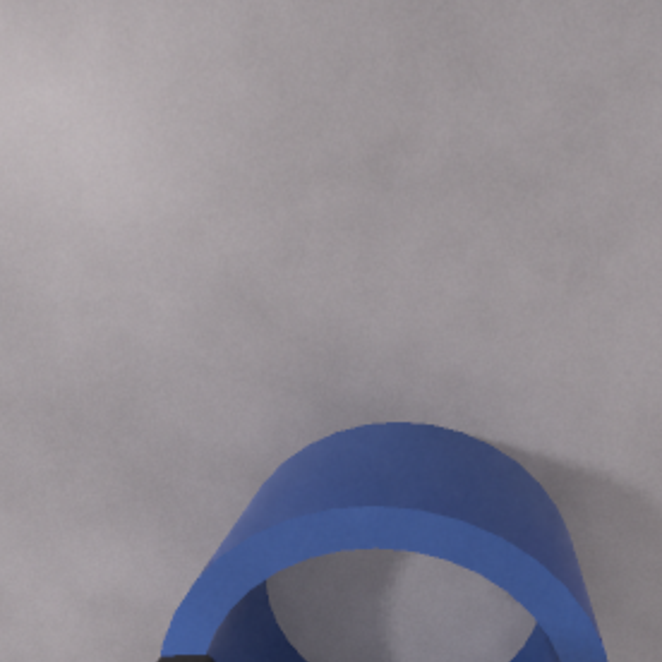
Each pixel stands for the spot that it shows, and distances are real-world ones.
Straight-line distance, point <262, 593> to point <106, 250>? 9.6 centimetres
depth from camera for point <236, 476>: 18 centimetres
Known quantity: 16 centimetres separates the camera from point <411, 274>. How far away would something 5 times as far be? 80 centimetres
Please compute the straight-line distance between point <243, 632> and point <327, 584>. 2.6 centimetres
